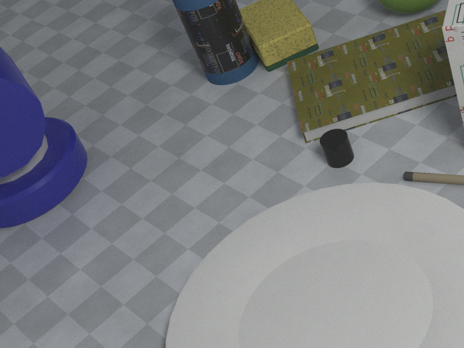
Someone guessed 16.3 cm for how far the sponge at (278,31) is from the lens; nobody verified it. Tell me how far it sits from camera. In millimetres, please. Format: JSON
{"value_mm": 943}
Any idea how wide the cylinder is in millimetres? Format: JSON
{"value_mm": 24}
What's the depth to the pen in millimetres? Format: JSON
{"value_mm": 746}
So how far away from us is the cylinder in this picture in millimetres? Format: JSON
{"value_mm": 795}
